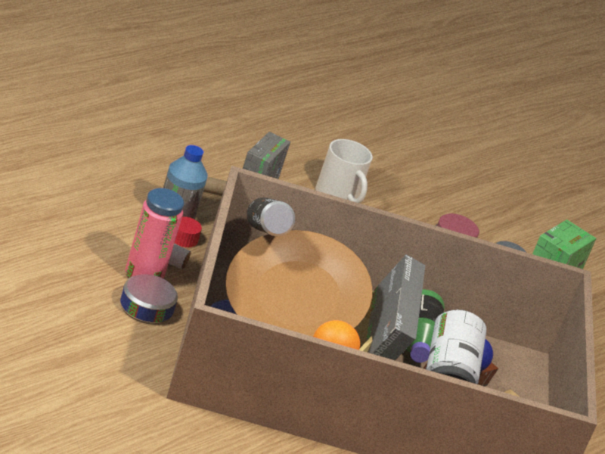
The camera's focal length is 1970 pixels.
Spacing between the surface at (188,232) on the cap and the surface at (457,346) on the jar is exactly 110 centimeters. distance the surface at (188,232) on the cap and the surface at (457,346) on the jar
110 centimeters.

